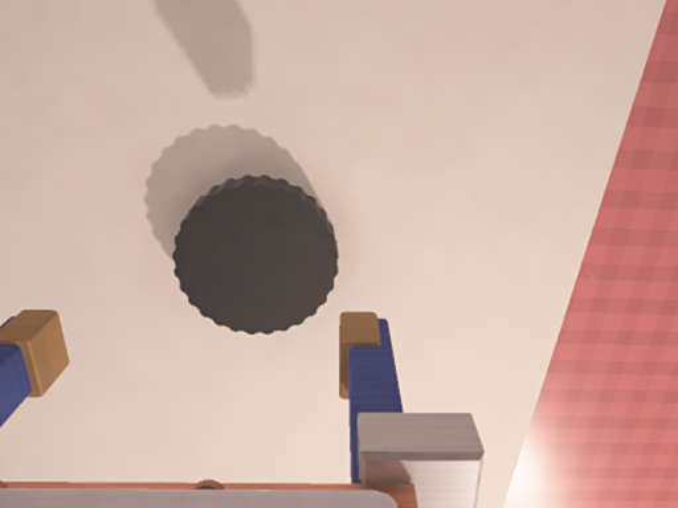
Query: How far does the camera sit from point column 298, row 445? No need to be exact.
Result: Approx. 22 centimetres.
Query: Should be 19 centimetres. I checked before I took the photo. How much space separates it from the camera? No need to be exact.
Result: 19 centimetres.
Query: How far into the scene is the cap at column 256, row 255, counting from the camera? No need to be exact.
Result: Approx. 15 centimetres.
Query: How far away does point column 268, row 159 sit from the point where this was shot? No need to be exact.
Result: Approx. 15 centimetres.
